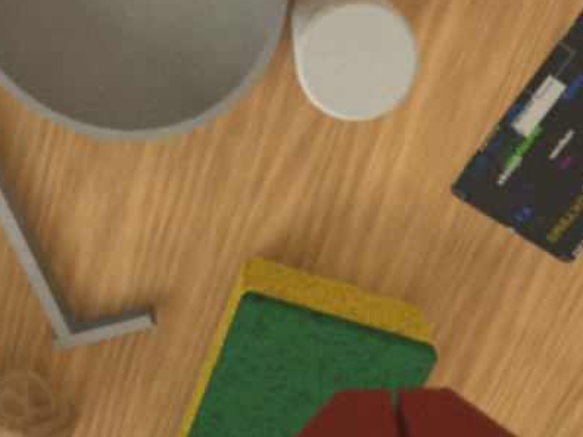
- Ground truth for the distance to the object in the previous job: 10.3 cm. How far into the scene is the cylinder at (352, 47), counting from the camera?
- Close to 16.1 cm.
